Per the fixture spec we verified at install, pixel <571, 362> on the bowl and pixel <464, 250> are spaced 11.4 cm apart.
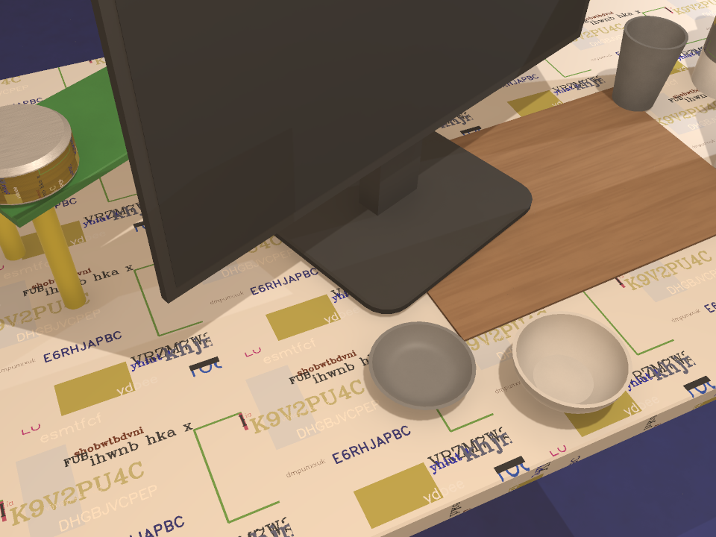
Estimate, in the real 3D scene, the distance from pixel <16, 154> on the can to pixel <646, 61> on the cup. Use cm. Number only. 50.7
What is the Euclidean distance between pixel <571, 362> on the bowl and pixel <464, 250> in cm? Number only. 11.4
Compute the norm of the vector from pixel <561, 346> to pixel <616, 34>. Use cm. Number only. 42.2
